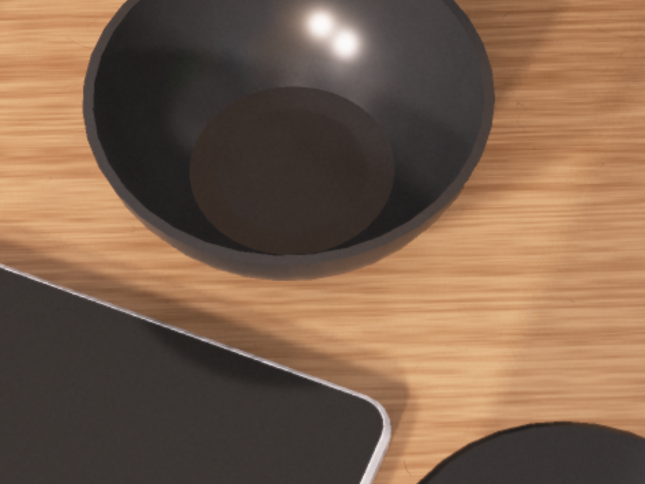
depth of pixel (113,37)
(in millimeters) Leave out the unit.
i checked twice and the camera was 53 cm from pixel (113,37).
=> 530
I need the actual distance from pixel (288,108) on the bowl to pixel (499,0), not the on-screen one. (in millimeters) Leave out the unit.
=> 83
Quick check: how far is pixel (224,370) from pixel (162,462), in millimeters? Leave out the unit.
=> 33
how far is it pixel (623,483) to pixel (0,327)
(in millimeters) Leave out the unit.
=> 220
